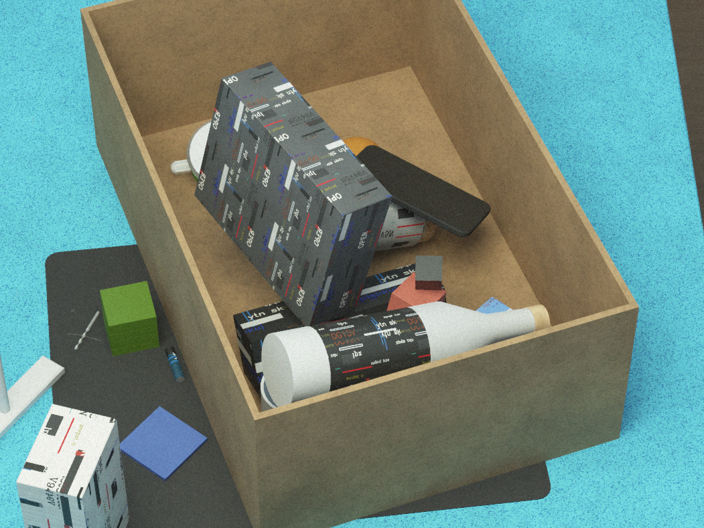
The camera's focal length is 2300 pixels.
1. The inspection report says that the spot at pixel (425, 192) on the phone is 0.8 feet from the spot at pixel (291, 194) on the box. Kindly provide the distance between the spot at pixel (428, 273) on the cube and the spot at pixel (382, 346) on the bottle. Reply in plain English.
Measured point to point, the spot at pixel (428, 273) on the cube and the spot at pixel (382, 346) on the bottle are 0.5 feet apart.
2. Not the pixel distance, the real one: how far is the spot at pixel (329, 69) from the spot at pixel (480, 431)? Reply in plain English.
The vector from the spot at pixel (329, 69) to the spot at pixel (480, 431) has a length of 1.9 feet.
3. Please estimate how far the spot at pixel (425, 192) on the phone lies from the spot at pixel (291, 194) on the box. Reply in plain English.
Straight-line distance, the spot at pixel (425, 192) on the phone to the spot at pixel (291, 194) on the box: 0.8 feet.
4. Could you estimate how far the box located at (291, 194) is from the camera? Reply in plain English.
The box located at (291, 194) is at a depth of 7.4 feet.
